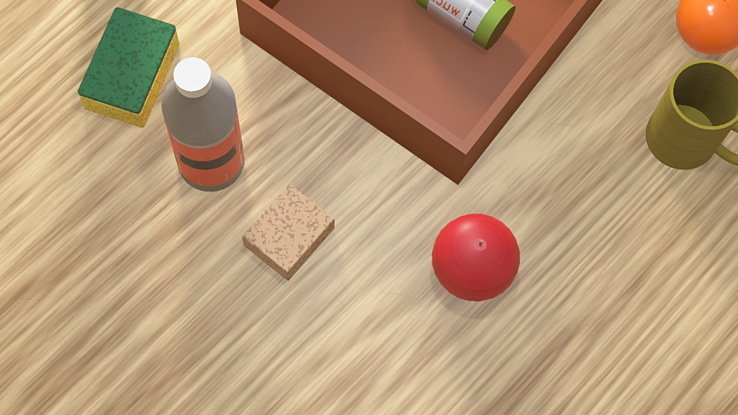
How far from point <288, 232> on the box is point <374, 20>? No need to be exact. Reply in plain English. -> Close to 0.24 m.
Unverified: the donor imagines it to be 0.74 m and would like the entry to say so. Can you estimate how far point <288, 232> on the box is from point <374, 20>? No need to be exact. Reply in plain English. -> ~0.24 m
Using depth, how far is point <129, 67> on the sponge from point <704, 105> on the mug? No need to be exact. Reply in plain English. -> They're about 0.54 m apart.
